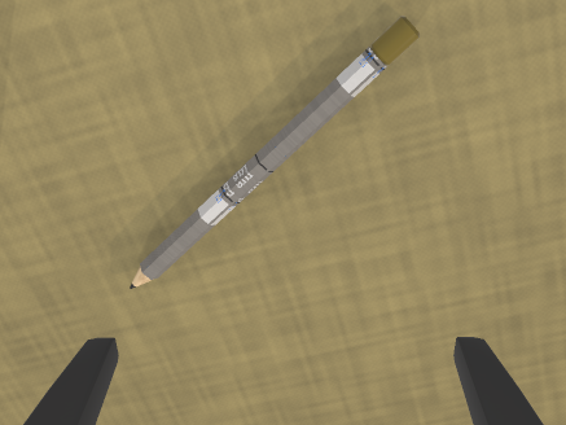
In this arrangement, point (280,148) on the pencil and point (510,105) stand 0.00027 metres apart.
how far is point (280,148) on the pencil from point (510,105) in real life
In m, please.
That 0.00027 metres doesn't fit this picture. I'd estimate 0.078 metres.

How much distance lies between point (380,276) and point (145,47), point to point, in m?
0.118 metres

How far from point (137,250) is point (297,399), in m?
0.095 metres

